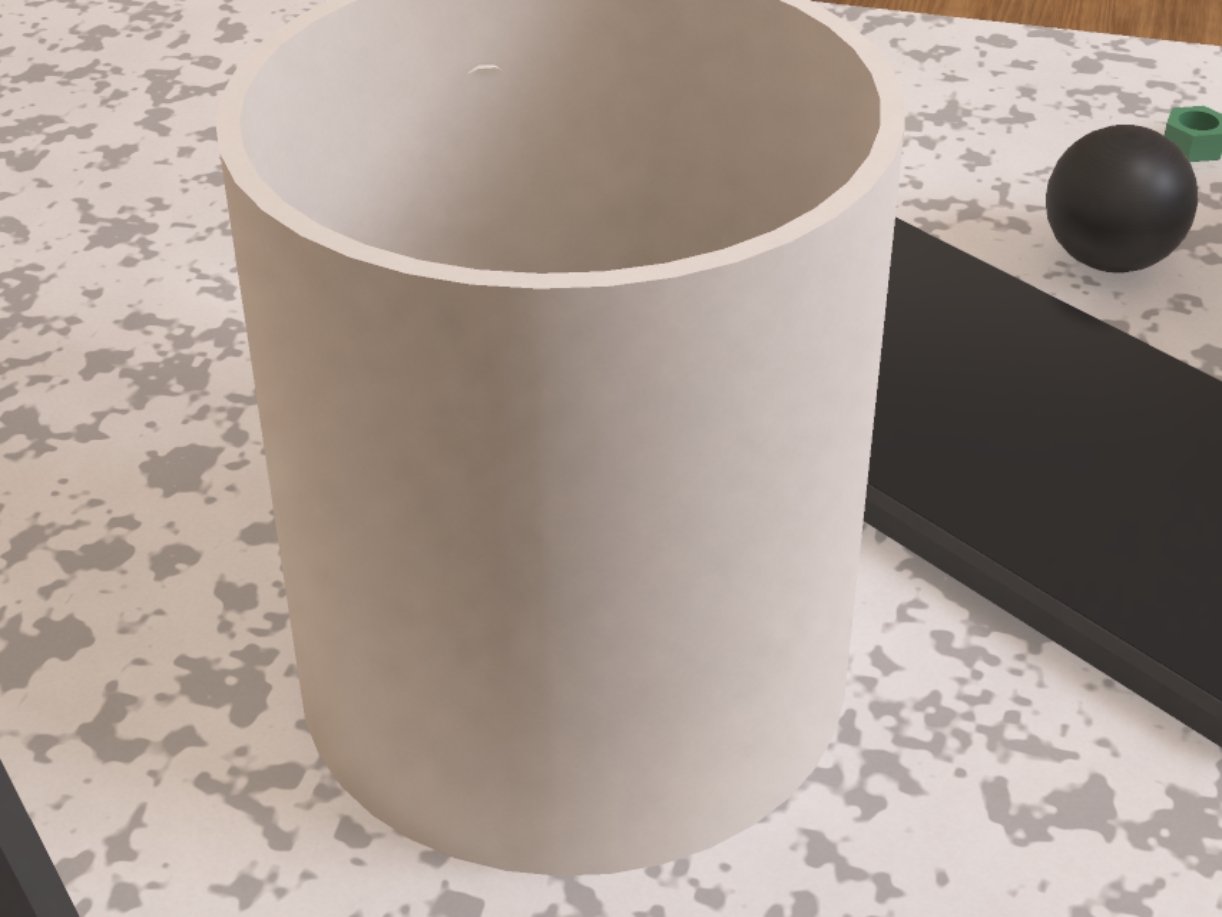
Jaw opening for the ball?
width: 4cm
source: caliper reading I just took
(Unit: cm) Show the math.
Real span ≈ 4.0 cm (from the question)
No estimate is needed, so the answer is 4.0 cm.
